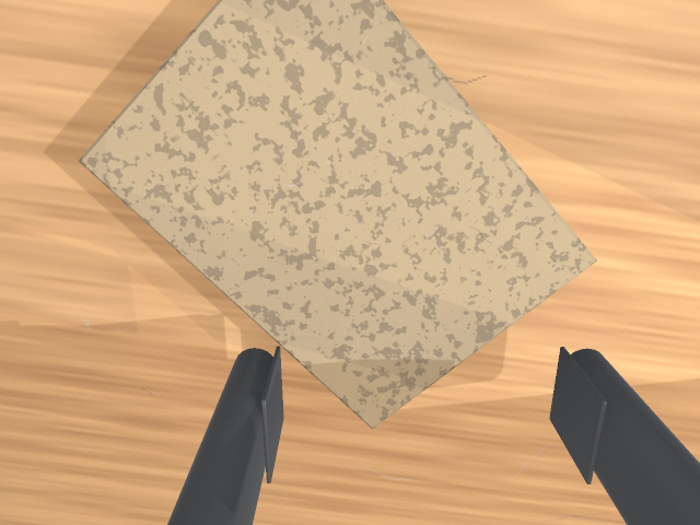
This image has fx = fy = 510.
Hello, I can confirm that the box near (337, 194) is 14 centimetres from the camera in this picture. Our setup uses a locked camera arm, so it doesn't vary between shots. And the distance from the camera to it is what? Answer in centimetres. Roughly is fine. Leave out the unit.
14

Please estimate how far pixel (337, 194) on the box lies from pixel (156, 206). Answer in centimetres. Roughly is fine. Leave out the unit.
5

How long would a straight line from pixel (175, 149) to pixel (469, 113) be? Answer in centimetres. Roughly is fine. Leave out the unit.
8

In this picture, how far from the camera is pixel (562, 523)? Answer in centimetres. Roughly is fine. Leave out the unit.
22

